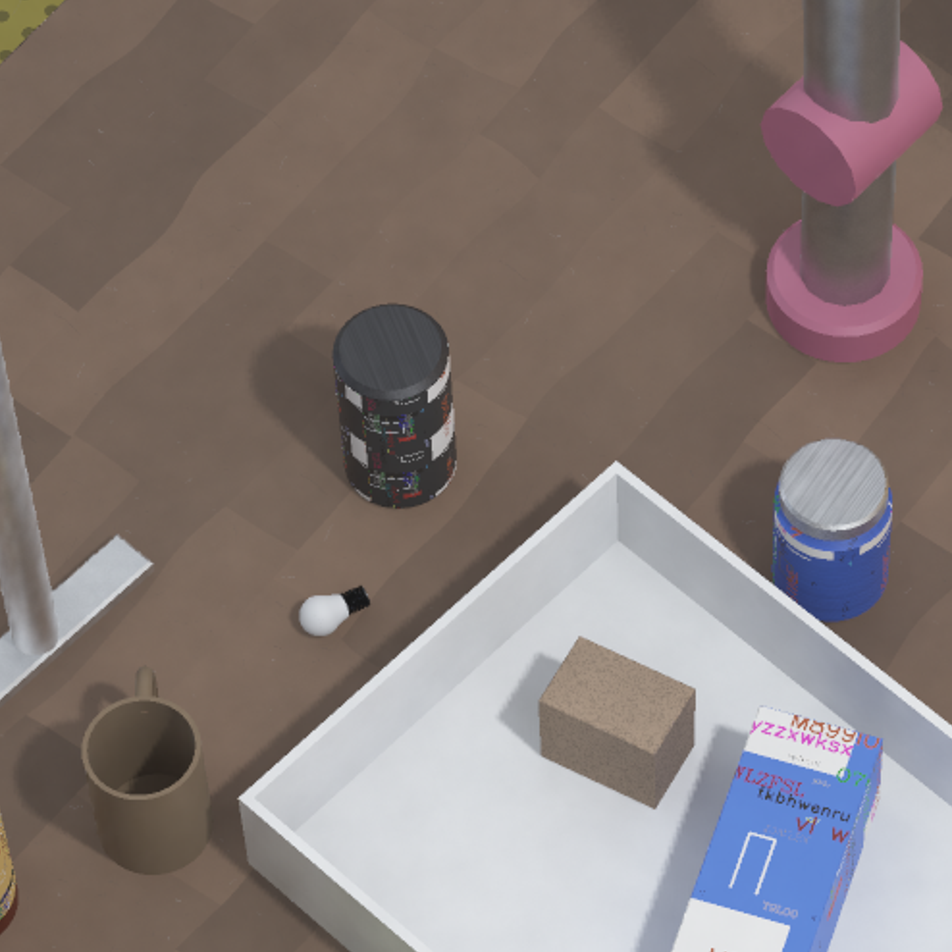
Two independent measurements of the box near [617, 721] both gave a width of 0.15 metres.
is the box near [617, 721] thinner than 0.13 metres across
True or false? False
